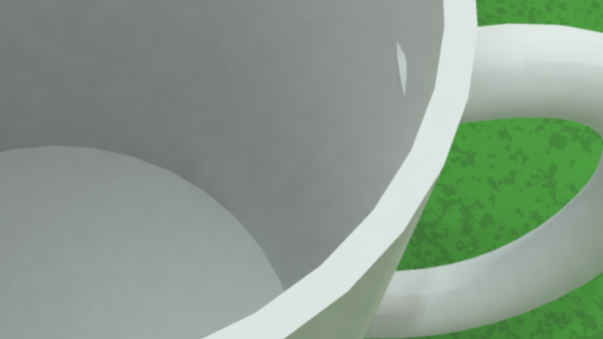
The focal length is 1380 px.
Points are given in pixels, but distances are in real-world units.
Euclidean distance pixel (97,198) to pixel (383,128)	0.09 m
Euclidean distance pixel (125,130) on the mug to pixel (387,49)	0.09 m
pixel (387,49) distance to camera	0.15 m
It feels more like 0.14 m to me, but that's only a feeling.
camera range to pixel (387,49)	0.15 m
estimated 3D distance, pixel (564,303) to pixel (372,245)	0.13 m
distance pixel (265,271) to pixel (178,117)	0.03 m
